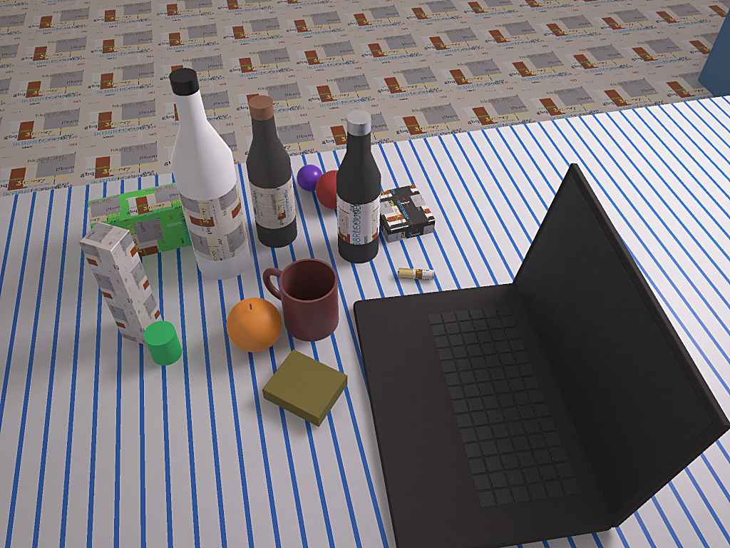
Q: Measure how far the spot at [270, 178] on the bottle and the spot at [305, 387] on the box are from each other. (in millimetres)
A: 282 millimetres
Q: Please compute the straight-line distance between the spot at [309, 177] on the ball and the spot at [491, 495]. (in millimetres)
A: 549 millimetres
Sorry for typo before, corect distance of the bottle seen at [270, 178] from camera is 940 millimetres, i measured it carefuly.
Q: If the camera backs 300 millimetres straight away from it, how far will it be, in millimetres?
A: 1240 millimetres
